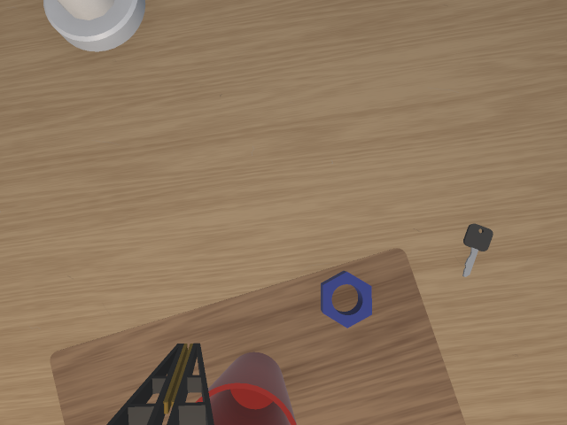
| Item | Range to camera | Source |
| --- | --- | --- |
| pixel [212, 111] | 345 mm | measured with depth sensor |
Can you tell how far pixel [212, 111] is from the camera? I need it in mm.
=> 345
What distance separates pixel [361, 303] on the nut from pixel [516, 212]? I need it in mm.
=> 147
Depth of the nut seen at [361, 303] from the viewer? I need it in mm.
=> 310
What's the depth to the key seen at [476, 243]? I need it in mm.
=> 330
